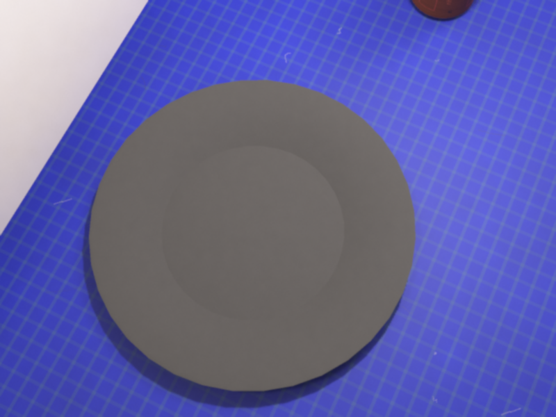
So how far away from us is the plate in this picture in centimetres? 52.5
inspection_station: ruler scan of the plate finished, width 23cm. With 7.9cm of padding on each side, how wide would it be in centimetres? 38.8
